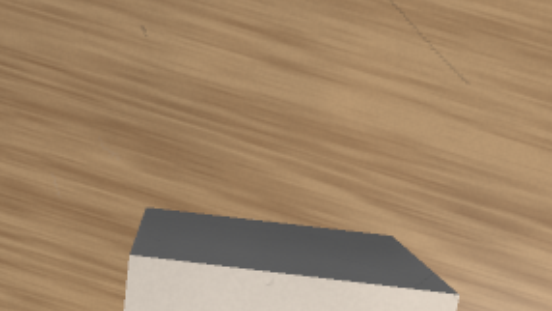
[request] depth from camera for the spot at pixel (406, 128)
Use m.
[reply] That's 0.142 metres.
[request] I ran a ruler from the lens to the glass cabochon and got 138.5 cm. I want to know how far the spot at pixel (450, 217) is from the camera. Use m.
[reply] Its depth is about 0.146 metres.
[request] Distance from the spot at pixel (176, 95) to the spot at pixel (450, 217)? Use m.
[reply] approx 0.065 metres
